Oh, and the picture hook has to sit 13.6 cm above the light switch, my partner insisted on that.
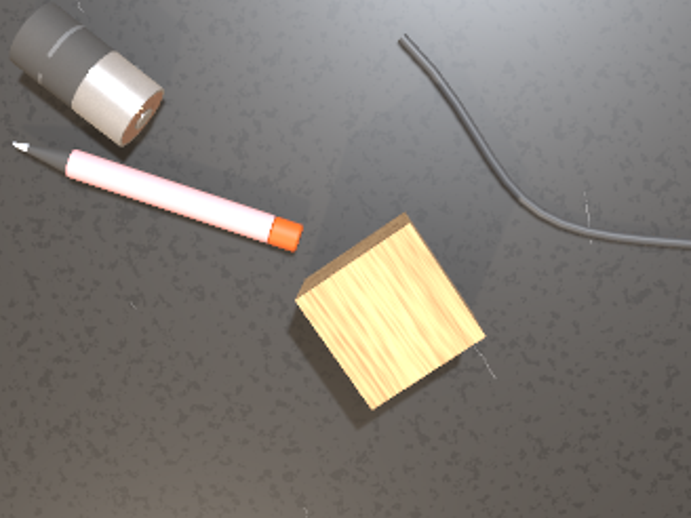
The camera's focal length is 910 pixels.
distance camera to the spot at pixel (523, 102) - 43.4 cm
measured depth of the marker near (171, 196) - 43.1 cm
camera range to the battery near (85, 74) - 40.5 cm
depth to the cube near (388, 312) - 38.9 cm
